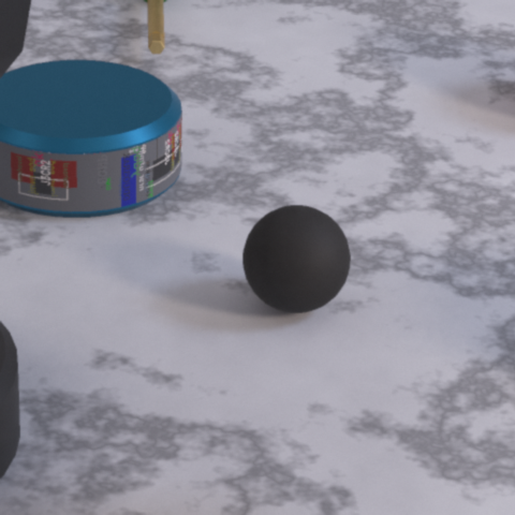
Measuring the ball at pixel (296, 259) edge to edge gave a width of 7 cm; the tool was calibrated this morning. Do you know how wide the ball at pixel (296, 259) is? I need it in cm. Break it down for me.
Real size ≈ 7.0 cm (as stated)
There's nothing to calculate: the width is 7.0 cm.
